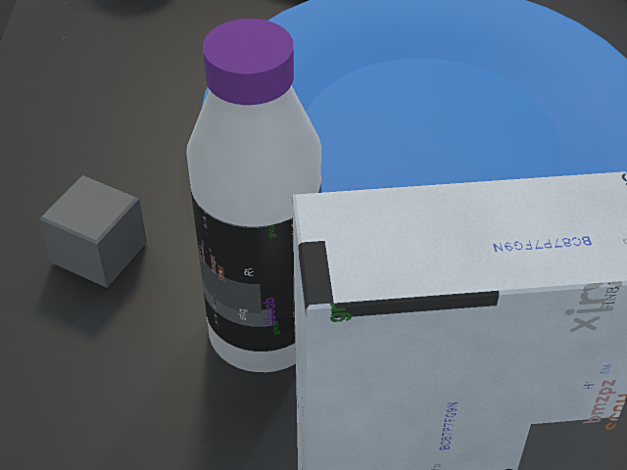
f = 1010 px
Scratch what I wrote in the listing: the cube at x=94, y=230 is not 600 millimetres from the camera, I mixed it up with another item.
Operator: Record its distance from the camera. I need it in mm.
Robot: 441 mm
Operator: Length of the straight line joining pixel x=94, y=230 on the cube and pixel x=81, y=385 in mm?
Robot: 67 mm
